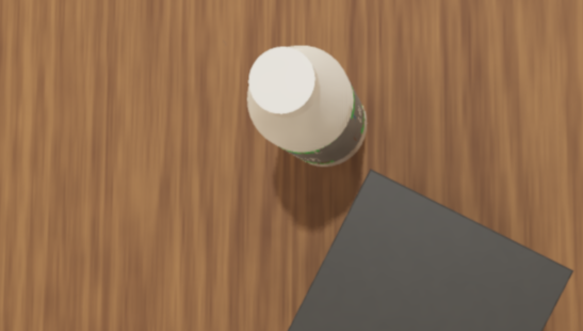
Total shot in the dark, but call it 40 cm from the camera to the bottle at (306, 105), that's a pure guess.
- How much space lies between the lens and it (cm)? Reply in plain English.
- Approximately 32.8 cm.
